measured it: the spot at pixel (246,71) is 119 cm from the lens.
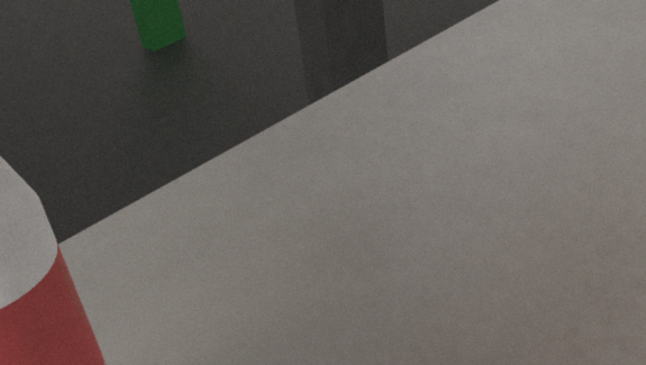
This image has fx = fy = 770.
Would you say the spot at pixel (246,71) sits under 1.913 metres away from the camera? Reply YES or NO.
YES
